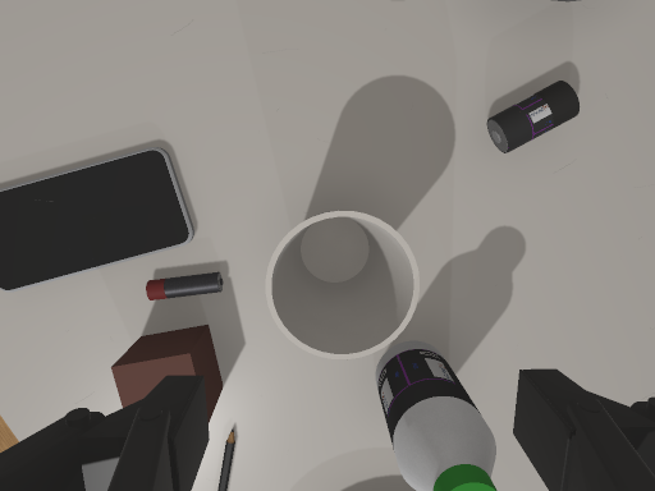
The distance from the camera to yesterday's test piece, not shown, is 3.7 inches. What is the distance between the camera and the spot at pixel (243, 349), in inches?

13.4 inches

